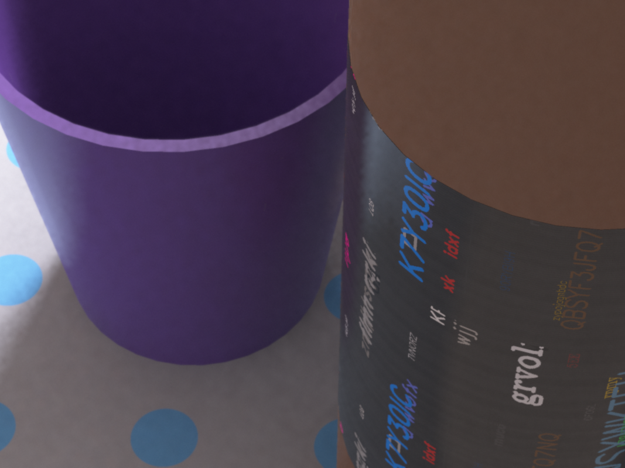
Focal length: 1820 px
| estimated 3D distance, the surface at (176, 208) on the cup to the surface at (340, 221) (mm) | 98 |
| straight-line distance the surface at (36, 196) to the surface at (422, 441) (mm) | 111 |
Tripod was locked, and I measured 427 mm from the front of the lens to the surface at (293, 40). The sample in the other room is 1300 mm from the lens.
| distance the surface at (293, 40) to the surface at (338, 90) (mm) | 71 |
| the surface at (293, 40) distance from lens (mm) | 427 |
